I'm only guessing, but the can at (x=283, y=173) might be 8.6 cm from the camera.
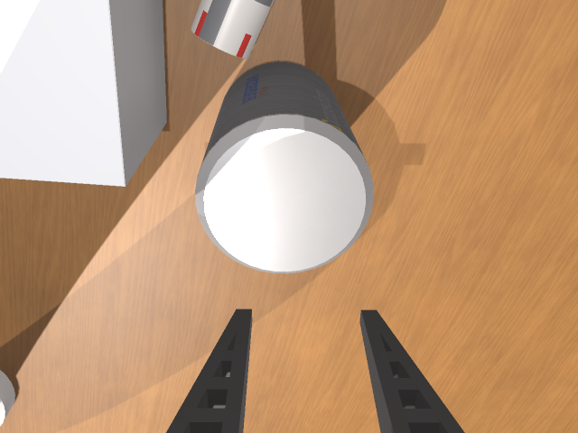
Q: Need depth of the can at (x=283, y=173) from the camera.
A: 17.7 cm
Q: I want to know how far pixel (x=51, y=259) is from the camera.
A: 32.4 cm
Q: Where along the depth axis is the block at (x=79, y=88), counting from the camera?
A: 17.6 cm
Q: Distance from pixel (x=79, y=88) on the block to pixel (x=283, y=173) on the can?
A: 8.6 cm
